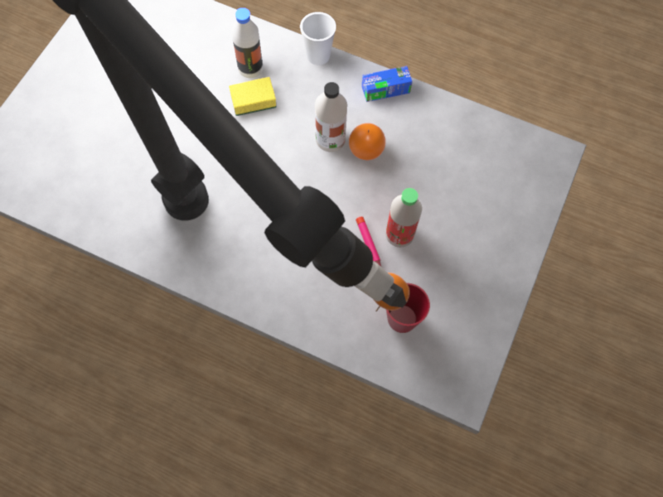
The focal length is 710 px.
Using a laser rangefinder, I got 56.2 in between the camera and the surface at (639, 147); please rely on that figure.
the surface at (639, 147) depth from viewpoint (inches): 56.2
